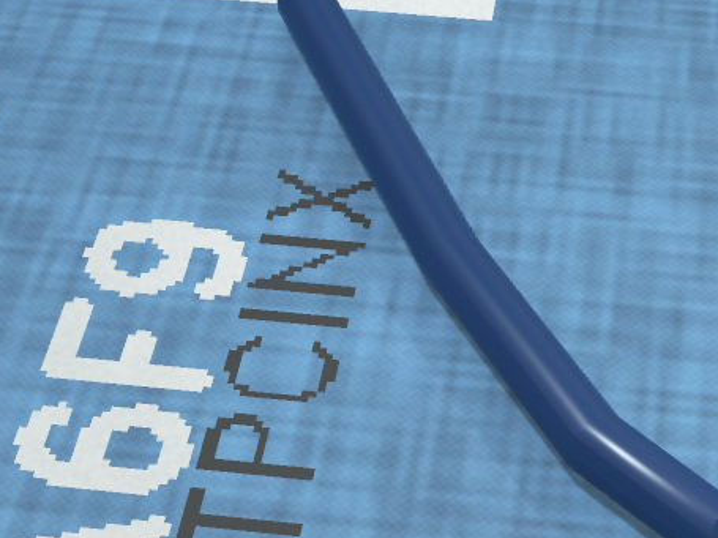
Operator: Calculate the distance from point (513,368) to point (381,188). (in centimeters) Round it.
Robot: 3
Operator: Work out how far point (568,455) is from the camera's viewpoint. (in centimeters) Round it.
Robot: 18
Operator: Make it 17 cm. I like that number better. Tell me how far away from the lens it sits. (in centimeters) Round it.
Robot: 18
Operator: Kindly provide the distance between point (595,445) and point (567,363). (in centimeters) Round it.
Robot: 1
